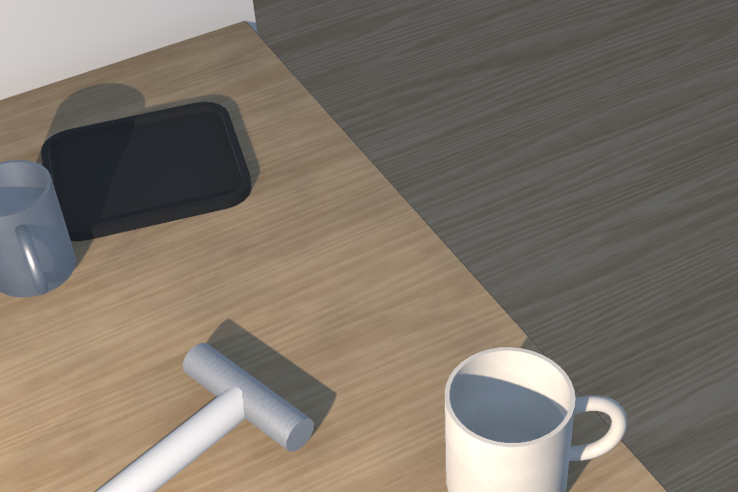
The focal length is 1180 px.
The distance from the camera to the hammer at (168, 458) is 797 millimetres.
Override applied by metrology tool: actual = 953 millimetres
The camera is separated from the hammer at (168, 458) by 953 millimetres.
